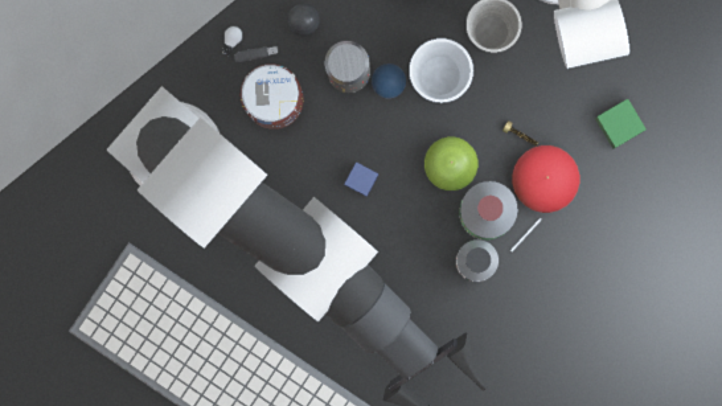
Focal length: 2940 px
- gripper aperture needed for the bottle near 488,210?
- Around 0.07 metres.
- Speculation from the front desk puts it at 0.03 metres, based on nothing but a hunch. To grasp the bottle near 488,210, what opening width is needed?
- Around 0.07 metres.
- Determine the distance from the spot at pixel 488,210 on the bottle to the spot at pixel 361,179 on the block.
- Around 0.21 metres.
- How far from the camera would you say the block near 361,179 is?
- Around 3.59 metres.
